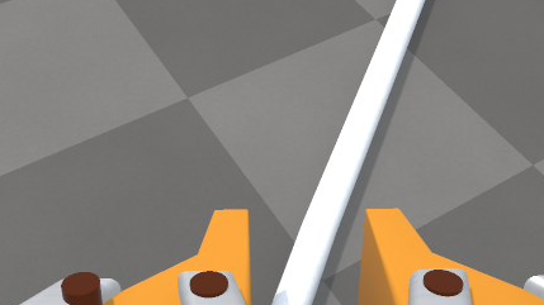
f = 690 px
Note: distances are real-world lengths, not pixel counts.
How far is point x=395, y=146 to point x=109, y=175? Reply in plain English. Looks like 5.6 centimetres.
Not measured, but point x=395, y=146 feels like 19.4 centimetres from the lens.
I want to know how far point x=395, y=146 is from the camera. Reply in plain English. I'd estimate 13.8 centimetres.
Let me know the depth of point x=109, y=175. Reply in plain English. Point x=109, y=175 sits about 13.1 centimetres away.
